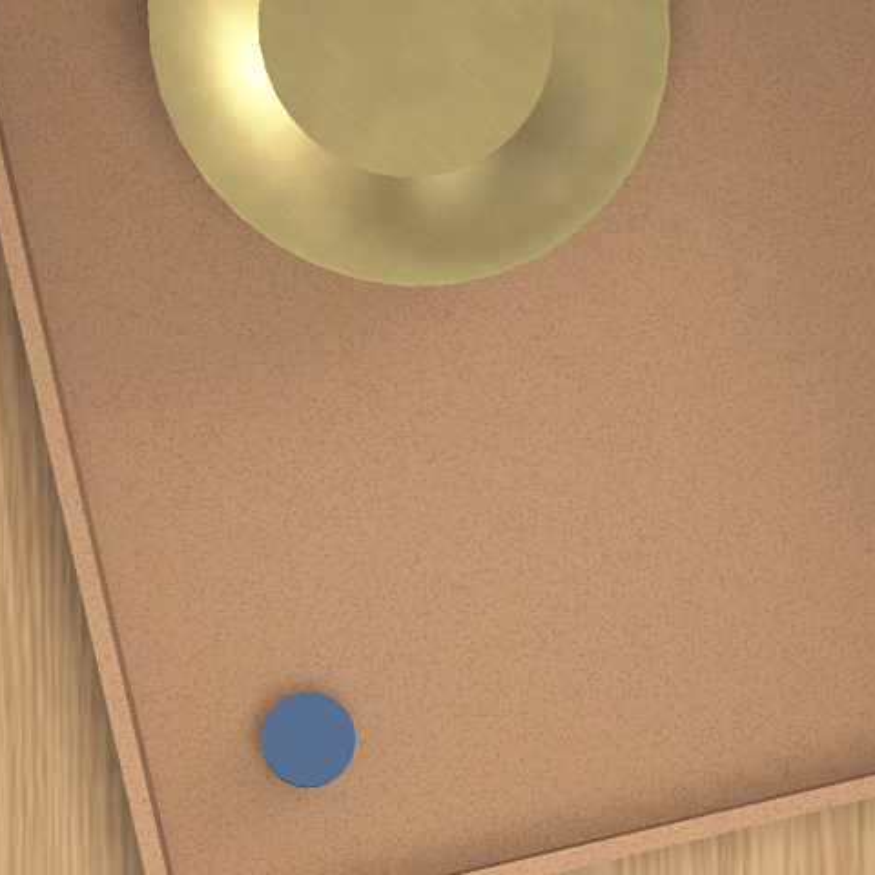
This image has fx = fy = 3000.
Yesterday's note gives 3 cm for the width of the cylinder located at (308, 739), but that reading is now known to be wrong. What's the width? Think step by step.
Distance ≈ 119.9 cm
Edges: (261, 739), (354, 739)
Apparent size = 354 - 261 = 93 px
True size = distance × apparent size / focal length = 119.9 × 93 / 3000 = 3.7 cm
